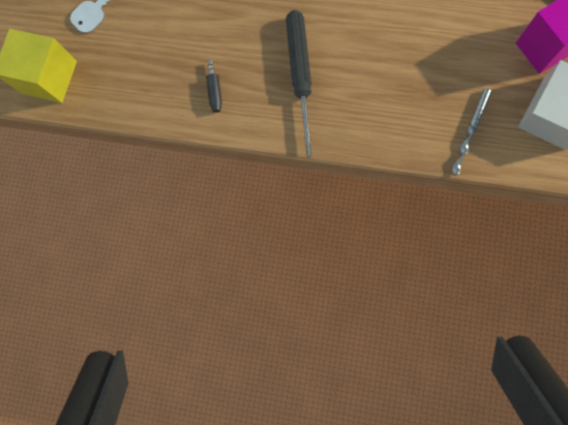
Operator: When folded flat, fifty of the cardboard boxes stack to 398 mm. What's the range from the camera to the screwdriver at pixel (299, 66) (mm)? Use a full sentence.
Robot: The screwdriver at pixel (299, 66) is at a depth of 391 mm.
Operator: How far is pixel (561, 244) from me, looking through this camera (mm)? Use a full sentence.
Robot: Pixel (561, 244) is at a depth of 958 mm.
